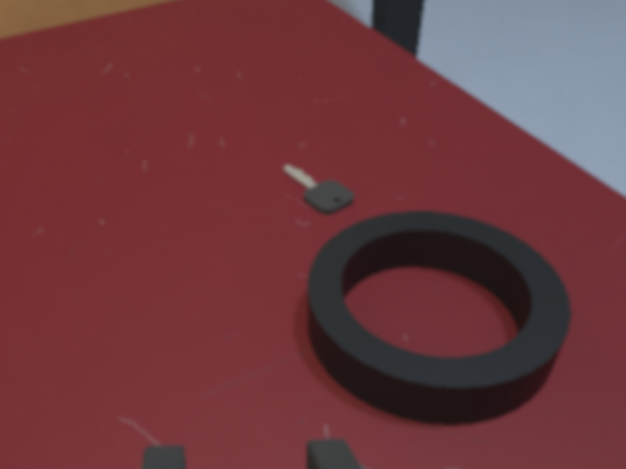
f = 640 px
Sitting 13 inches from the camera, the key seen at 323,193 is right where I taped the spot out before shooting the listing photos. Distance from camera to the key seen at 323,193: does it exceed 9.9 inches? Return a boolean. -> True
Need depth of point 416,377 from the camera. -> 8.7 inches
